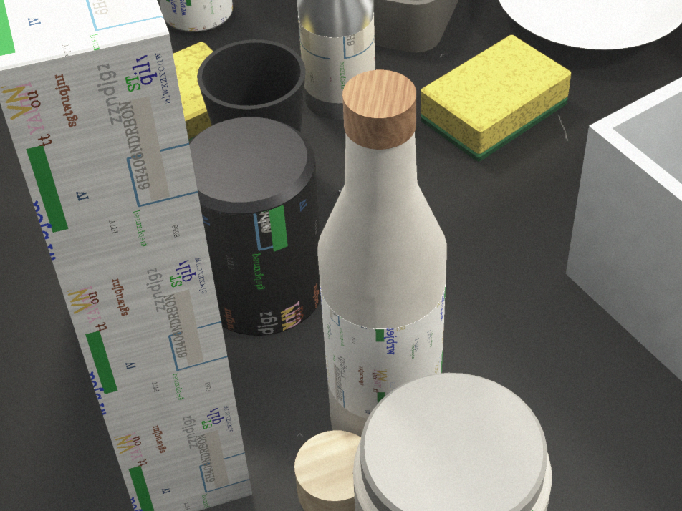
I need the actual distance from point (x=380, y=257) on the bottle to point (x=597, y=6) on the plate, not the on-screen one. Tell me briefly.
It comes to 45 centimetres.
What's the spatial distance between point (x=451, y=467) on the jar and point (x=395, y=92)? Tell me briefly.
The distance is about 16 centimetres.
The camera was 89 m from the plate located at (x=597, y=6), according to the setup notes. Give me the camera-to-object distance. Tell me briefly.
89 m can't be right. It looks like about 89 centimetres.
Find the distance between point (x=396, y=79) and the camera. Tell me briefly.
49 centimetres from the camera.
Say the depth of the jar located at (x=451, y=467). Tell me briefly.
Roughly 51 centimetres.
